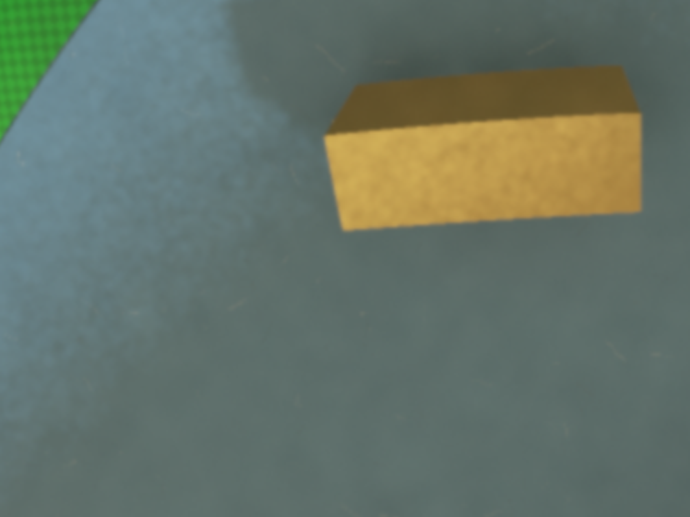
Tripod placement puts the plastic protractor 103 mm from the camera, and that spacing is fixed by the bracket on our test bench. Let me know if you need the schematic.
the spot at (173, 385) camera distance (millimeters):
466
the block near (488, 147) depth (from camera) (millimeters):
286
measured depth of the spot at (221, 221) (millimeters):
400
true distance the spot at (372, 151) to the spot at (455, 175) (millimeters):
33
